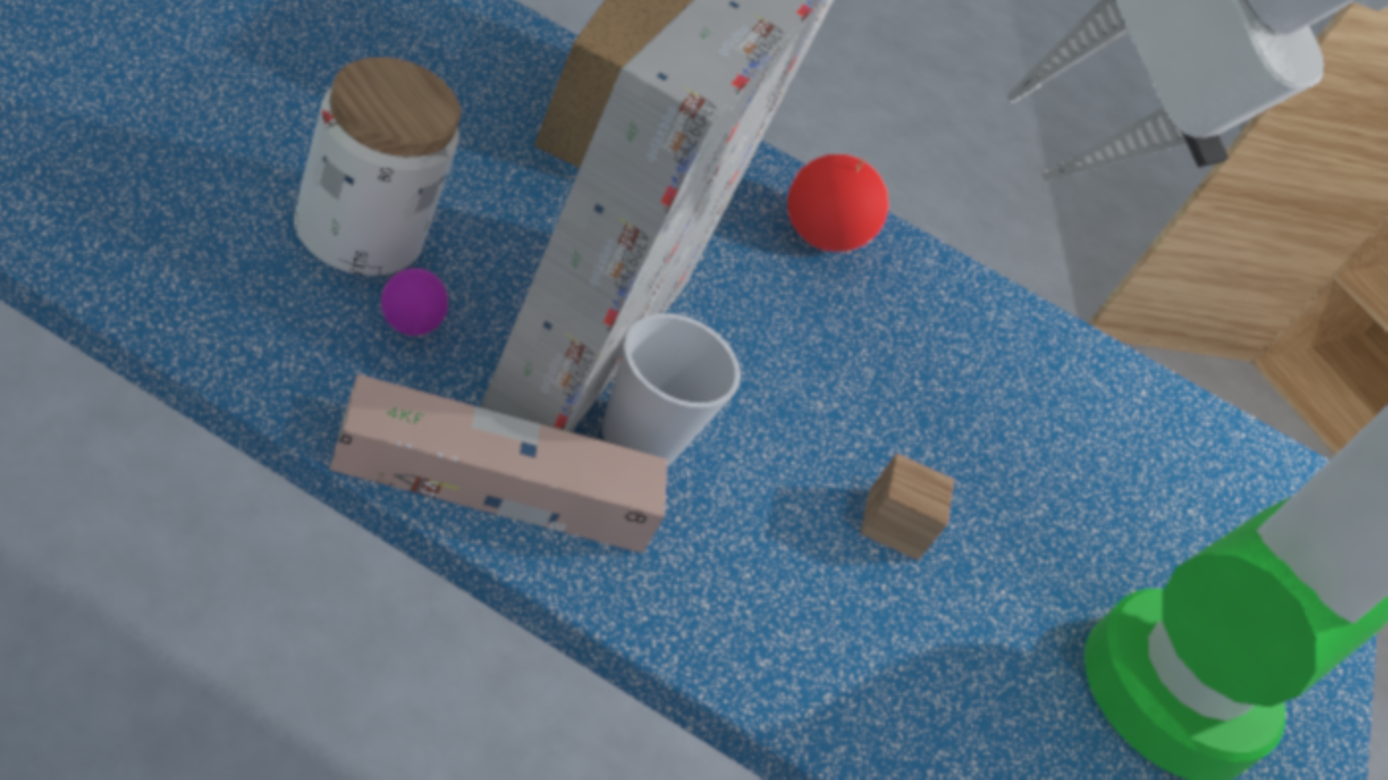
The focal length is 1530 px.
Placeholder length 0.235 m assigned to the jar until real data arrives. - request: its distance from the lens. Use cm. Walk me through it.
Real size ≈ 13.8 cm
Opposite edges: (341, 267), (410, 63)
Size in pixels = √((410 − 341)² + (267 − 63)²) = 215 px
Depth = focal length × real size ÷ size in pixels = 1530 × 13.8 ÷ 215 = 98.2 cm
